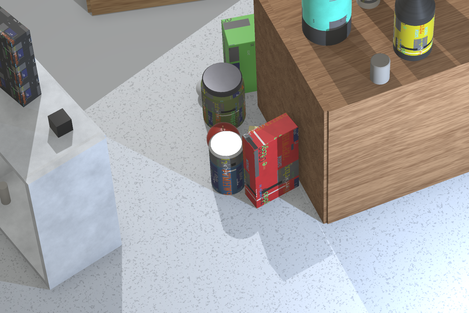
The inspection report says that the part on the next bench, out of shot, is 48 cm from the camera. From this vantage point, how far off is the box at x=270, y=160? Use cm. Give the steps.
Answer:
True size: about 10.8 cm
Edge pixels: (243, 161), (298, 159)
Apparent size = sqrt((298 - 243)^2 + (161 - 159)^2) = 55 px
Focal length: about 1860 px
Depth = focal length * true size / apparent size = 1860 * 10.8 / 55 = 365.2 cm
